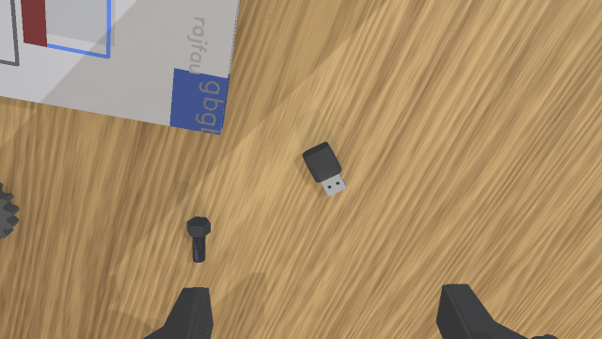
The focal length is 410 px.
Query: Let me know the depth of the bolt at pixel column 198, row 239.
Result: 251 mm
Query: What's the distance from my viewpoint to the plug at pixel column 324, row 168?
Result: 233 mm
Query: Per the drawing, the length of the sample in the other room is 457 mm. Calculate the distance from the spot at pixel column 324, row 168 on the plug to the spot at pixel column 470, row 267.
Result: 131 mm
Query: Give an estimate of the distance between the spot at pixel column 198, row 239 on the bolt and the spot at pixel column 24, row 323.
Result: 149 mm
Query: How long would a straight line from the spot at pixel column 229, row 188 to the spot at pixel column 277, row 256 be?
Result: 58 mm
